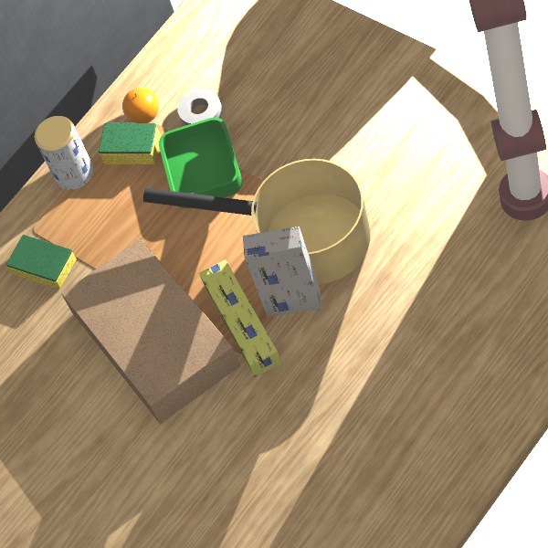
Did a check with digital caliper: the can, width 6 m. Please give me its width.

About 6 centimeters, going by the photo. Is 6 m a typo?

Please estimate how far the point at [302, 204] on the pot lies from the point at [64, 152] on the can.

38 centimeters.

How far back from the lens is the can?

296 centimeters.

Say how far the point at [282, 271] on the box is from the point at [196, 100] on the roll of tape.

45 centimeters.

